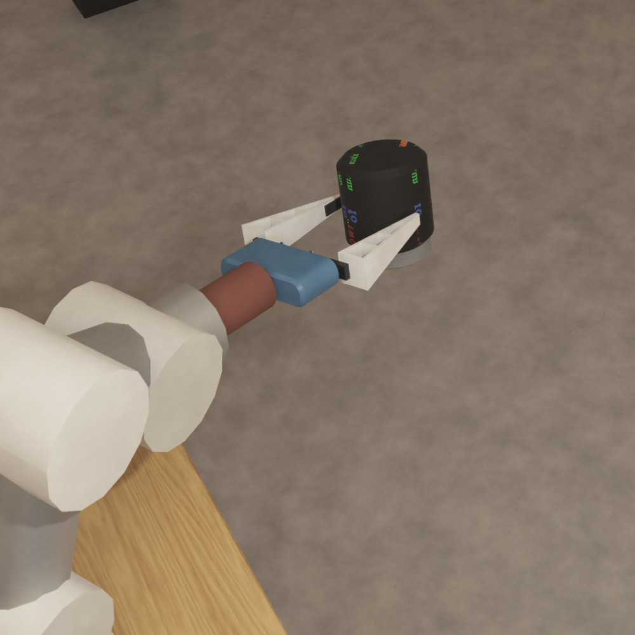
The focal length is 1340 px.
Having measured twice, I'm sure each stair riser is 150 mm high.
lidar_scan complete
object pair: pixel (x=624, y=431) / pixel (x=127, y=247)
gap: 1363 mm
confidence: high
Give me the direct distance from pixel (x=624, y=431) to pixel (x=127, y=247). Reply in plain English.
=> 1363 mm
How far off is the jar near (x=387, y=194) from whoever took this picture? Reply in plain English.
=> The camera is 1618 mm from the jar near (x=387, y=194).
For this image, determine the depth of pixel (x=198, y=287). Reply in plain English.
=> The depth is 3404 mm.
